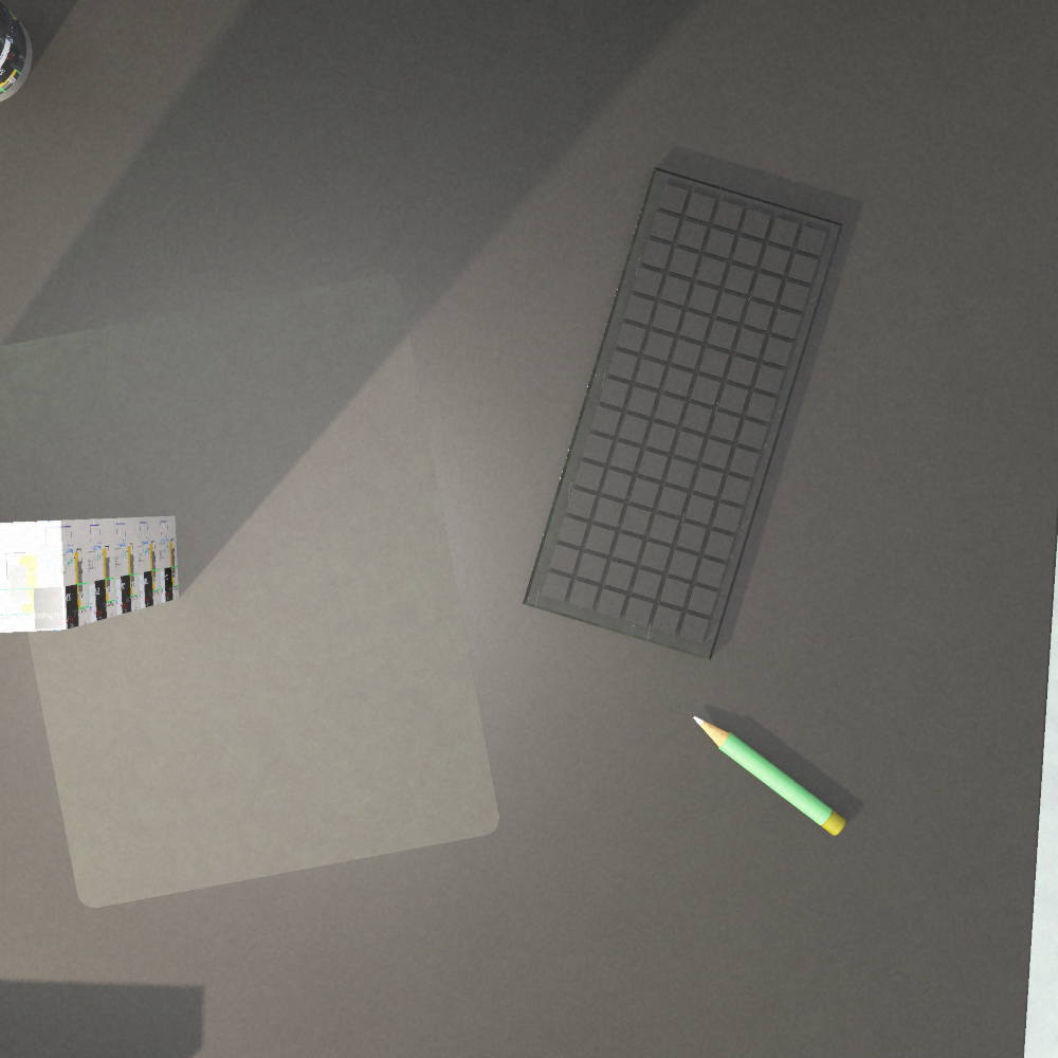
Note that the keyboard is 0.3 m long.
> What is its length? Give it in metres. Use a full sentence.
The true length of the keyboard, not its pixel size, is 0.3 m.
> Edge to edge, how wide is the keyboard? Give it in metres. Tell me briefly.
In reality, the keyboard is 0.13 m wide.
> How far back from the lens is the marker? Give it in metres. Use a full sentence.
Relative to the camera, the marker sits at a depth of 1.26 m.
